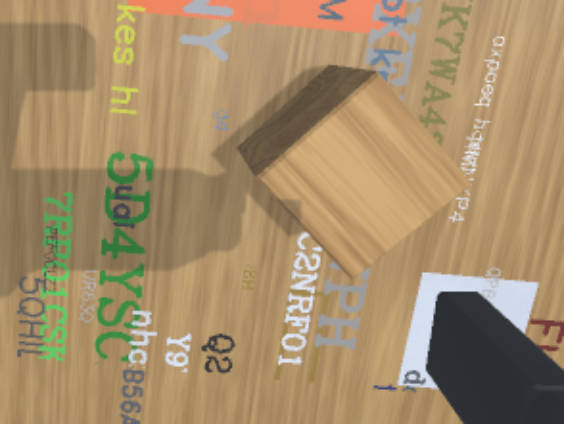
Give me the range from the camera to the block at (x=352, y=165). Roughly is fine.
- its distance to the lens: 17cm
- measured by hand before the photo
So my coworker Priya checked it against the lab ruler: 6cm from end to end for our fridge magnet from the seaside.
17cm

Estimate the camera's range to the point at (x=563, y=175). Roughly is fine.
About 25cm

